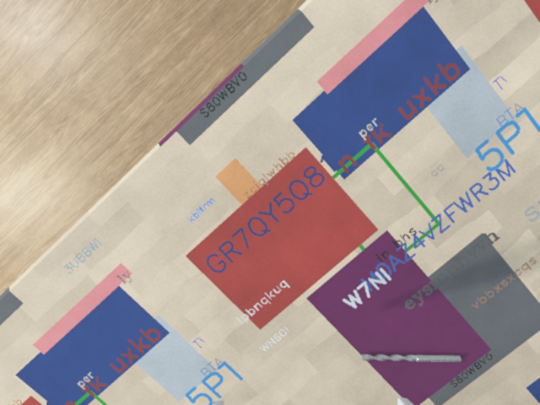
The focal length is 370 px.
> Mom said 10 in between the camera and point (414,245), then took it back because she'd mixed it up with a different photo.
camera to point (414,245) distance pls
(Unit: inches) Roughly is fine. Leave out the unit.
7
